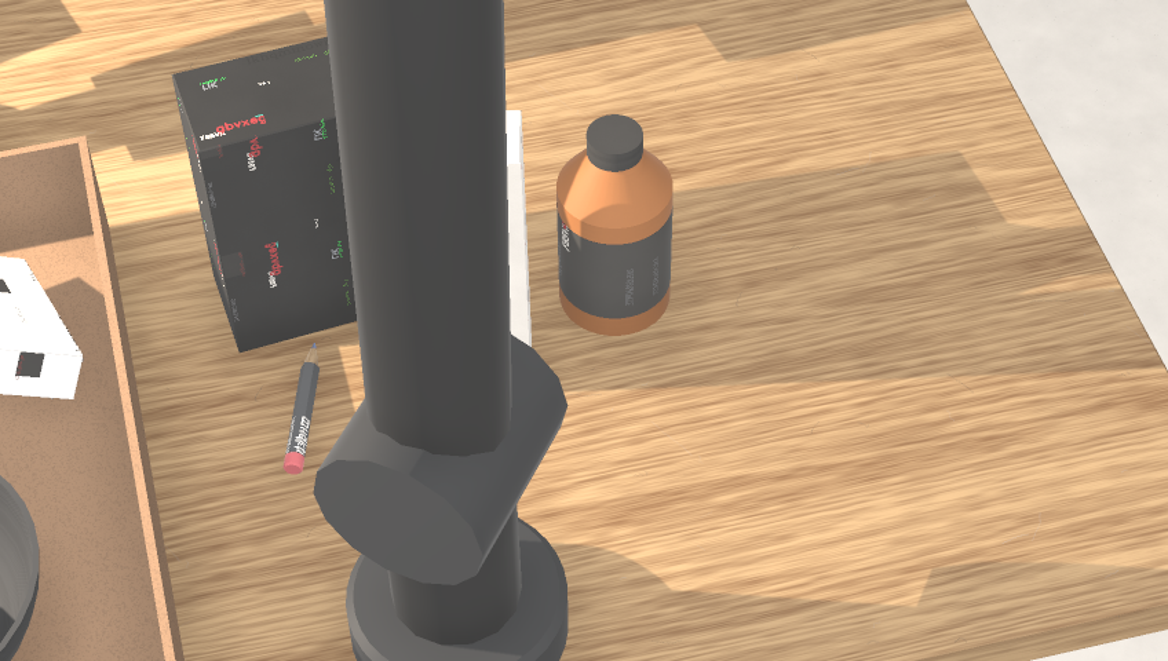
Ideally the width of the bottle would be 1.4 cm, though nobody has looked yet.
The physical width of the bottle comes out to 6.1 cm.
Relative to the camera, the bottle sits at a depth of 116.7 cm.
